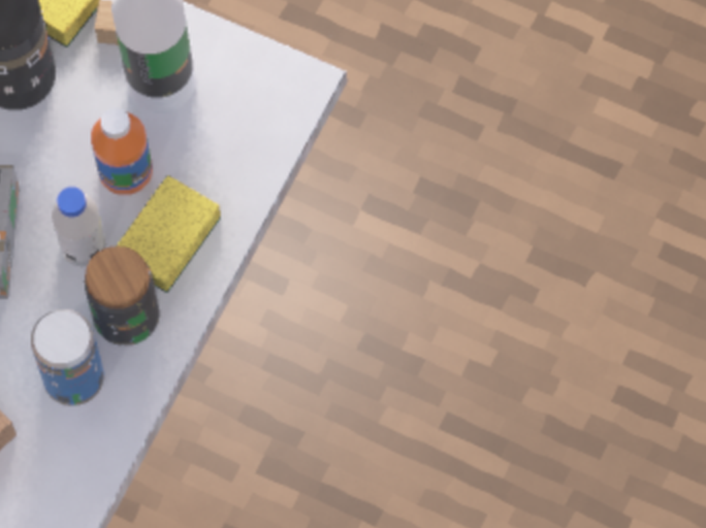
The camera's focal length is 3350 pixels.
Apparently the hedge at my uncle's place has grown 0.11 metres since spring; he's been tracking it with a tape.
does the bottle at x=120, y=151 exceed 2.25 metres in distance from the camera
Yep.

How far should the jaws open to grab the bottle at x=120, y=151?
0.05 metres.

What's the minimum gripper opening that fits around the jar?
0.07 metres.

